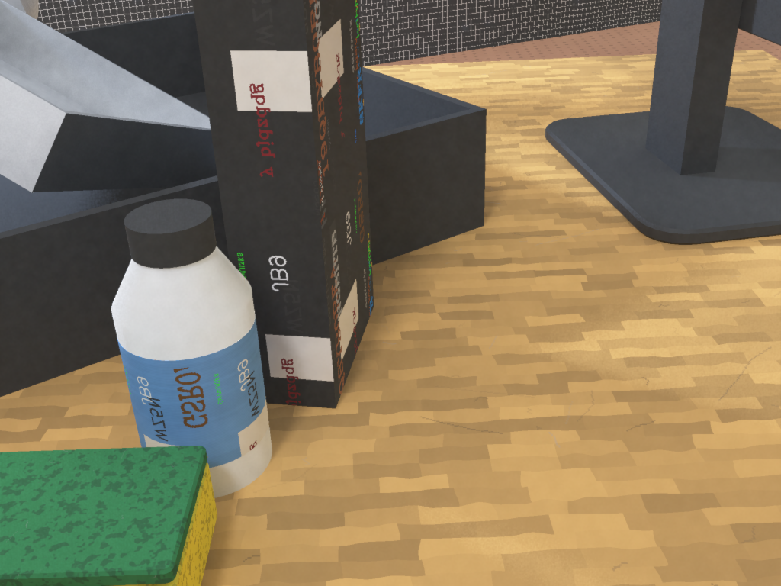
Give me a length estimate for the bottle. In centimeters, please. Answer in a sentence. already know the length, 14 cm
That's given as 14 cm.
